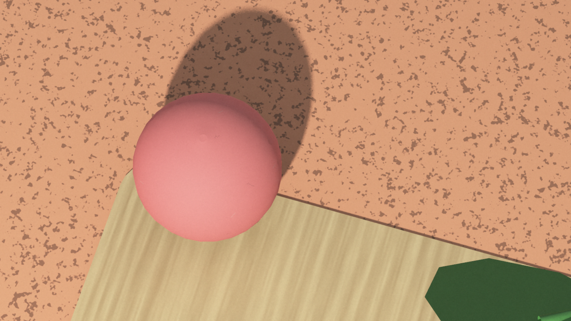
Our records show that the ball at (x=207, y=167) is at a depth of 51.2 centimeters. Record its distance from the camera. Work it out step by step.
Depth = 51.2 cm (given)
No estimate is needed, so the answer is 51.2 cm.
